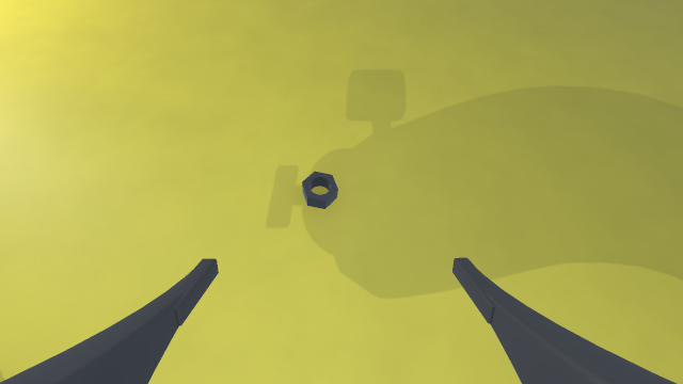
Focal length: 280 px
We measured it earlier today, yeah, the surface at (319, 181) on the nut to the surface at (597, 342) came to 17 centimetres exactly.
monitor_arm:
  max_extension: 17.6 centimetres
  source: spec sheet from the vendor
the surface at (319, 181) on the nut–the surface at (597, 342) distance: 17 centimetres
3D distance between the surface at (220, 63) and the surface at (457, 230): 22.7 centimetres
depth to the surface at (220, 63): 23.7 centimetres
